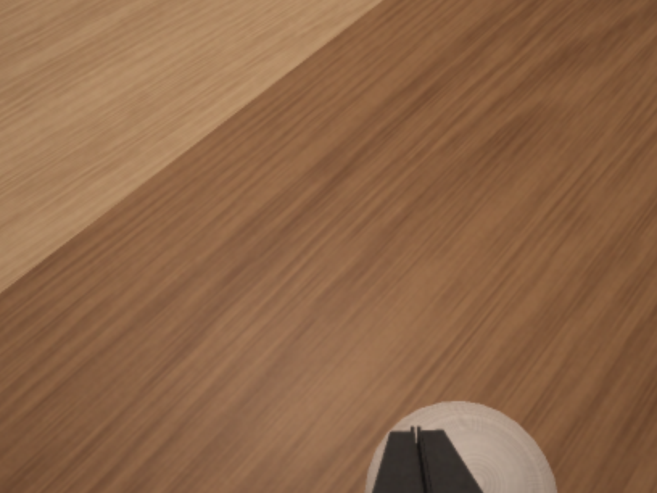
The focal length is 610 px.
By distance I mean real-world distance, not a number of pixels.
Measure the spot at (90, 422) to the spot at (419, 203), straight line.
approximately 15.6 cm
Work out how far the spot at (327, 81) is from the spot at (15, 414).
approximately 20 cm
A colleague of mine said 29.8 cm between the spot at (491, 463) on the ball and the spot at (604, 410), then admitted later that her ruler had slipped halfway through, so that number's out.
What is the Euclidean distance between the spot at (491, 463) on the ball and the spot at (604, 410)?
approximately 8.5 cm
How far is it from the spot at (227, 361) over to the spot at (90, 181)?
approximately 11 cm
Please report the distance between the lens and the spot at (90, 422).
approximately 22.3 cm
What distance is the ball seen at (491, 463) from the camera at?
approximately 15.7 cm
